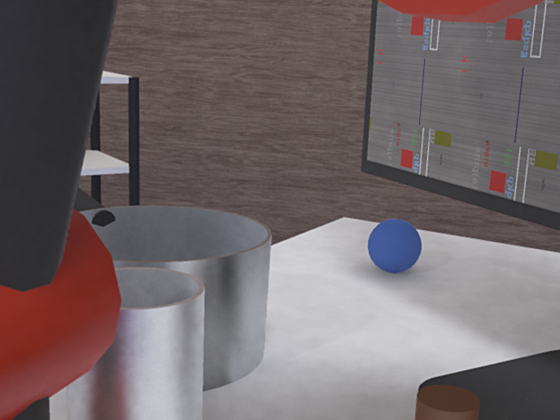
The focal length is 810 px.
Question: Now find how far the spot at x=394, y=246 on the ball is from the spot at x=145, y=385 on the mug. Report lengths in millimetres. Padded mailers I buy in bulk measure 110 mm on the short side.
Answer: Around 445 mm, point to point.

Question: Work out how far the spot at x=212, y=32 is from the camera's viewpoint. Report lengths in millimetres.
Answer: Around 2899 mm.

